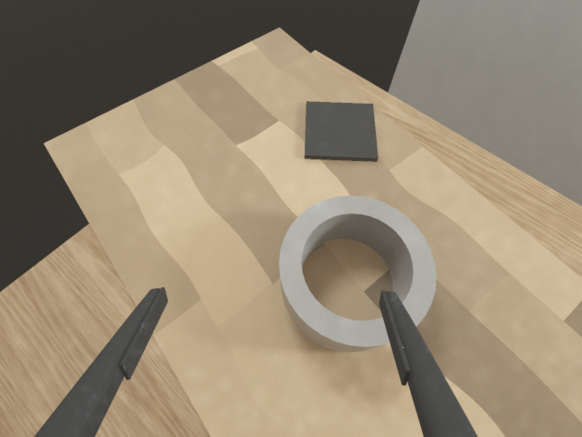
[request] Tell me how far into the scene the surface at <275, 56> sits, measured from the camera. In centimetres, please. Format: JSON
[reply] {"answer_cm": 38.4}
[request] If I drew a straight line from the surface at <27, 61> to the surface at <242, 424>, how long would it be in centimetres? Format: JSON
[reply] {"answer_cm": 223.1}
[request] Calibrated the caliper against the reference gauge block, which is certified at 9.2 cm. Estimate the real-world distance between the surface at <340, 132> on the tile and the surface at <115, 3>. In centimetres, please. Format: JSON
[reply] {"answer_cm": 228.1}
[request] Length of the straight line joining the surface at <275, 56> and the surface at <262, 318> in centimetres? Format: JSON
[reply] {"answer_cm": 30.1}
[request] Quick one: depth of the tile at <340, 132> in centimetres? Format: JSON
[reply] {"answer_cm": 32.6}
